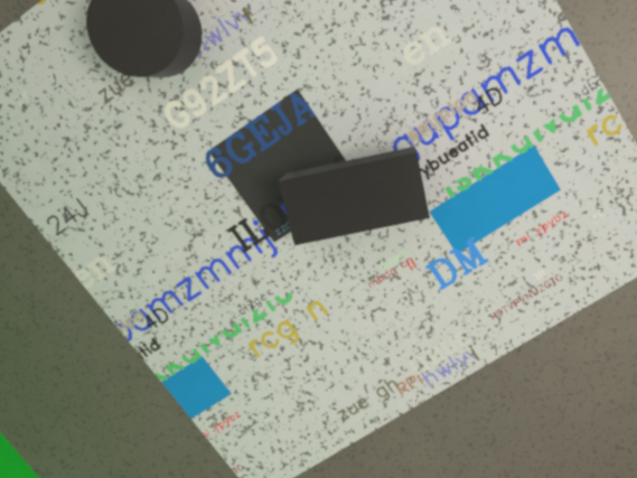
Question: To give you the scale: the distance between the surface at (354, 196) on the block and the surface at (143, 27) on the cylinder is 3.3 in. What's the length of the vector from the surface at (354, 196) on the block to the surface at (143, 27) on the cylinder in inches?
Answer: 3.3 in.

